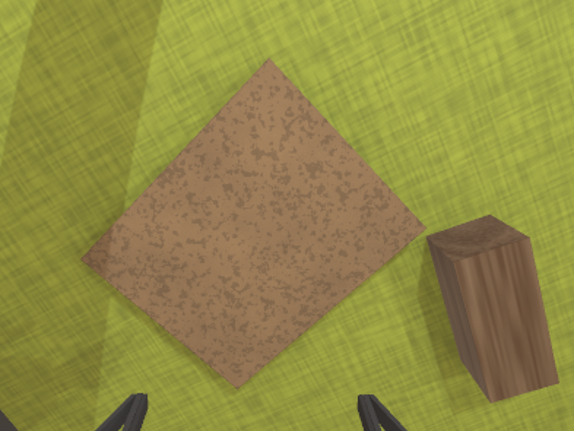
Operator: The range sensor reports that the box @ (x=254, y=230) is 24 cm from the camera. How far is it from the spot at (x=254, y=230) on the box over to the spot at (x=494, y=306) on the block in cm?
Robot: Roughly 13.5 centimetres
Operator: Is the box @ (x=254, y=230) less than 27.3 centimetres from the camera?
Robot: Yes
